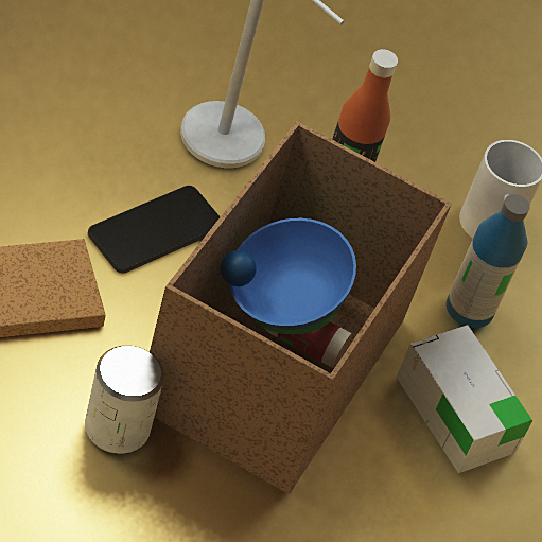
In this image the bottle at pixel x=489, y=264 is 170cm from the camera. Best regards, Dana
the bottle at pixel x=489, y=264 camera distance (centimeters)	170
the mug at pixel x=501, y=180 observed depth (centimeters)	177
